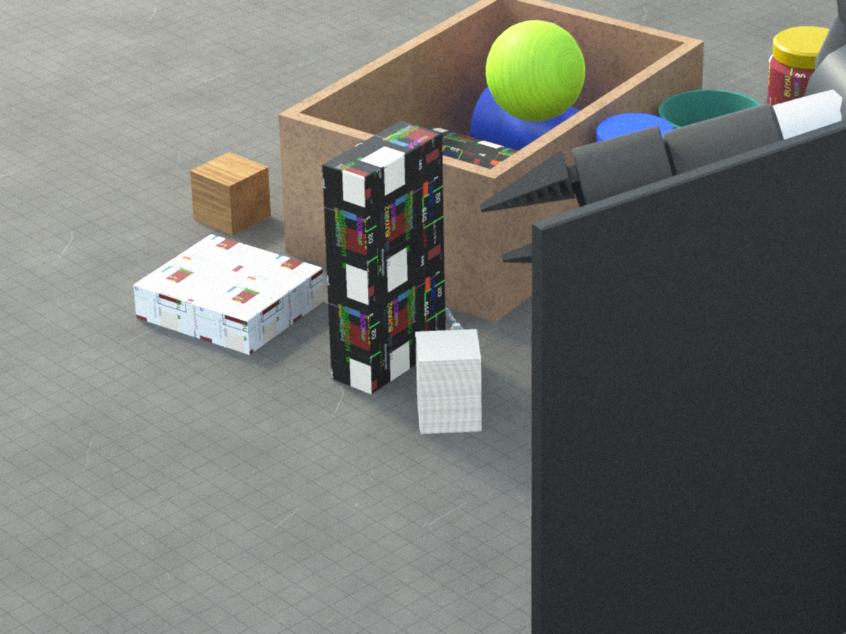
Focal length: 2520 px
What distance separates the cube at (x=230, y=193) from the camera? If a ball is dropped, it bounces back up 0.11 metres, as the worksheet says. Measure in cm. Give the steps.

Real size ≈ 6.3 cm
Edge pixels: (191, 196), (269, 191)
Size in pixels = sqrt((269 - 191)^2 + (196 - 191)^2) = 78 px
Distance = focal length * real size / size in pixels = 2520 * 6.3 / 78 = 203.5 cm
